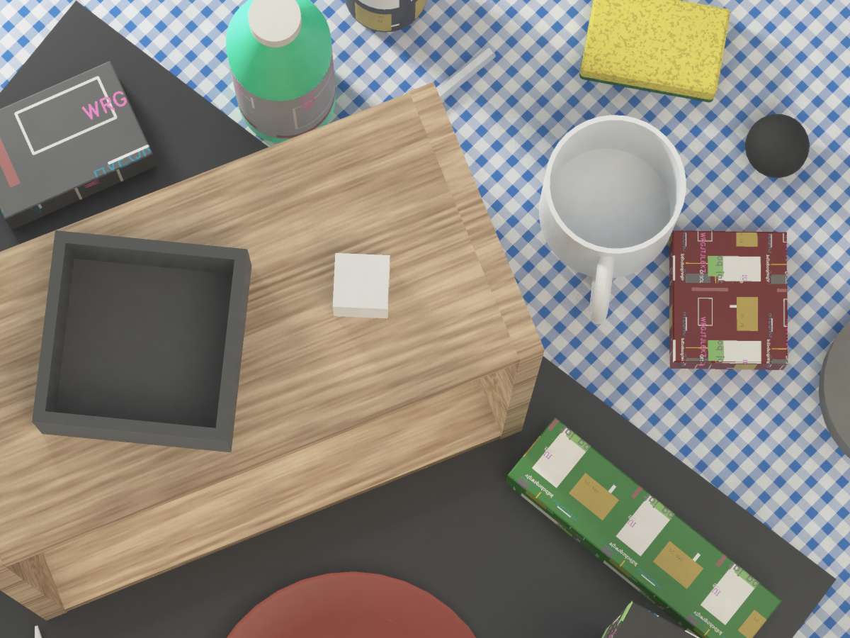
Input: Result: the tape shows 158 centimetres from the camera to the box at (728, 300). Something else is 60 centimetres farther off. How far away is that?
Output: 218 centimetres
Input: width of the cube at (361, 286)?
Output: 2 centimetres
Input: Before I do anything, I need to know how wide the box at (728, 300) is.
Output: 6 centimetres
